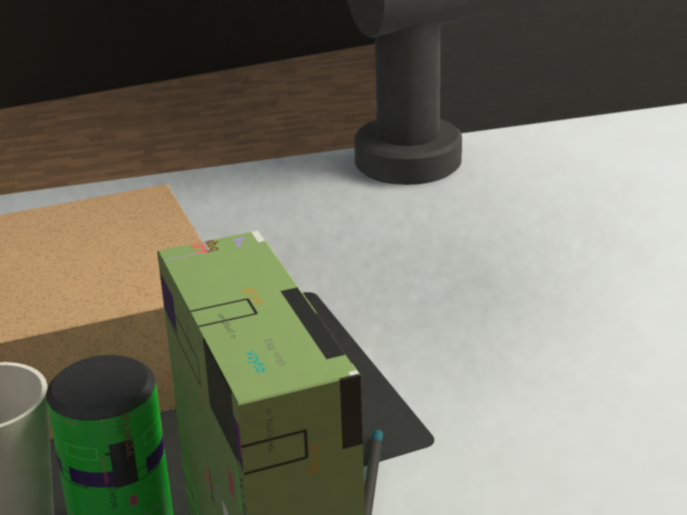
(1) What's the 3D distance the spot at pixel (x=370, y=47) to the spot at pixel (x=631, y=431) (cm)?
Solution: 267.7
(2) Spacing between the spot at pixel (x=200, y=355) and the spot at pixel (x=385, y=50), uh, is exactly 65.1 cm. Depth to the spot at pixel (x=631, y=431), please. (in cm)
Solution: 86.6
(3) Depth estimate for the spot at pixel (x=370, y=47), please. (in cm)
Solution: 344
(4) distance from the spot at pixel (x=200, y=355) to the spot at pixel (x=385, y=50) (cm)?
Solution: 65.1
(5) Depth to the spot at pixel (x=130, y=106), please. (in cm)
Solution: 309.8
